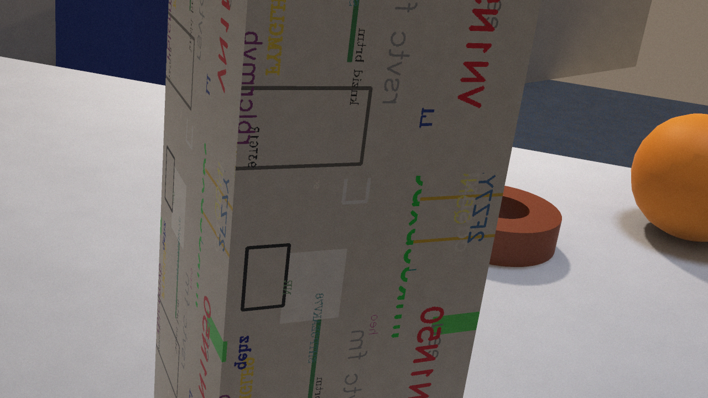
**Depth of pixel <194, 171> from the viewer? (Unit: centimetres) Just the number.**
22.9

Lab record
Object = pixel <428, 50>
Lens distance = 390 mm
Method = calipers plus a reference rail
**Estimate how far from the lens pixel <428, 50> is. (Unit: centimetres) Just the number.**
39

